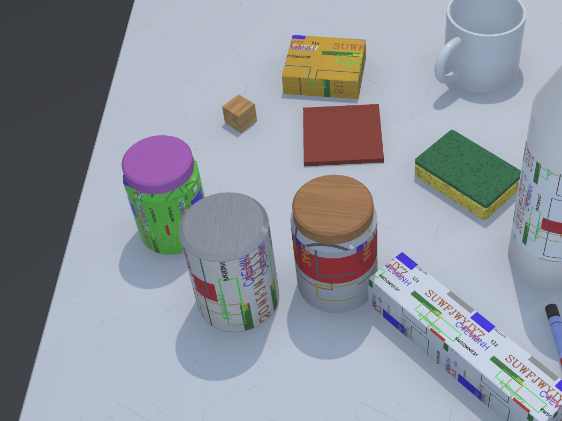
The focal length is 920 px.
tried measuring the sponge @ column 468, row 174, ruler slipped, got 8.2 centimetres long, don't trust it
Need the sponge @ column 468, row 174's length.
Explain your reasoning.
Distance ~ 91.3 cm
Endpoints: (428, 148), (508, 199)
Size in pixels = sqrt((508 - 428)**2 + (199 - 148)**2) = 95 px
Real size = distance * size in pixels / focal length = 91.3 * 95 / 920 = 9.4 cm
